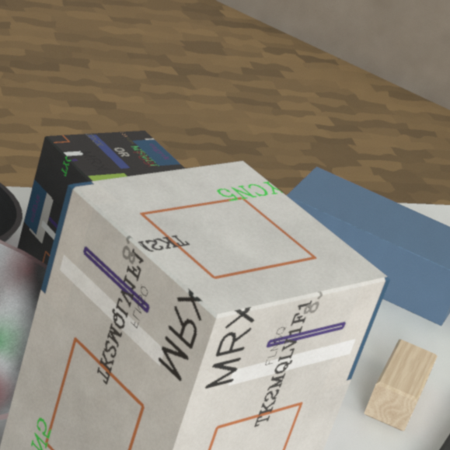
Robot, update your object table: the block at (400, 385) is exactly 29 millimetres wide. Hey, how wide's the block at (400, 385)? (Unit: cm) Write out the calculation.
Actual span ≈ 2.9 cm, as given
So the width is 2.9 cm.
